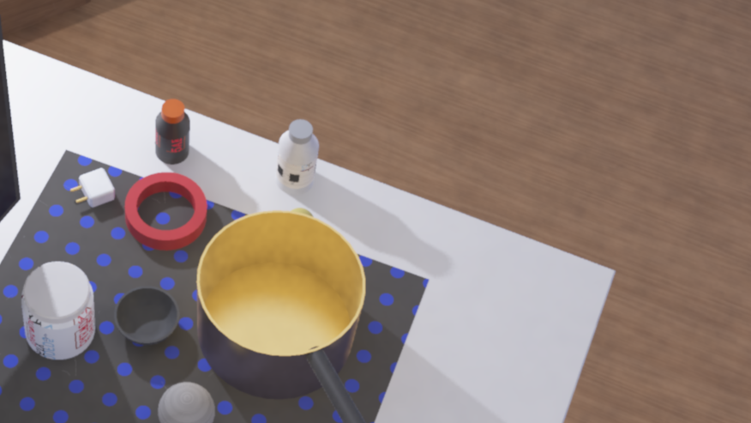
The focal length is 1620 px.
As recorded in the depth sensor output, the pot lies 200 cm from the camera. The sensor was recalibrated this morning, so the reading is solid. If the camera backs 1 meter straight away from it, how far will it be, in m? 3 meters
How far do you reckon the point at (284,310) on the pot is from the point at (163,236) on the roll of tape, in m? 0.18 meters
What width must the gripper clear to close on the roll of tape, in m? 0.1 meters
